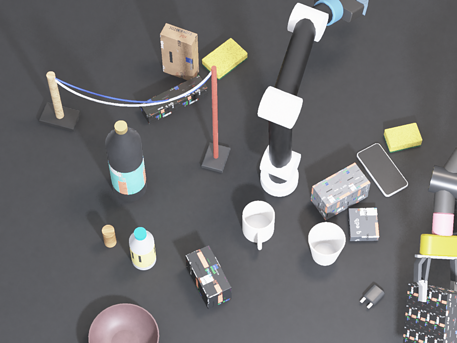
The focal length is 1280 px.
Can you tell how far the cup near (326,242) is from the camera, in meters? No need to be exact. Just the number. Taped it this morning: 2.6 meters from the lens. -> 2.6
